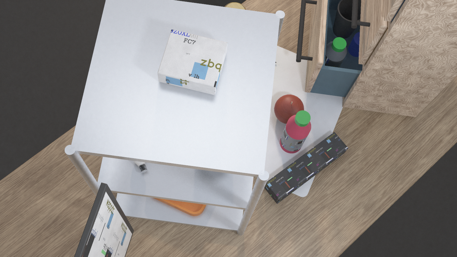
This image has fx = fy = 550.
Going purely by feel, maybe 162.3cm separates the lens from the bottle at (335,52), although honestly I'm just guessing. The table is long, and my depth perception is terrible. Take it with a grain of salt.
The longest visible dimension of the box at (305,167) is 19.9cm.
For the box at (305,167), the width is 4.9cm.
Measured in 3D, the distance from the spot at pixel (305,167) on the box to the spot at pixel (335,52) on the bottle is 26.2cm.
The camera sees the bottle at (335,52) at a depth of 120.6cm.
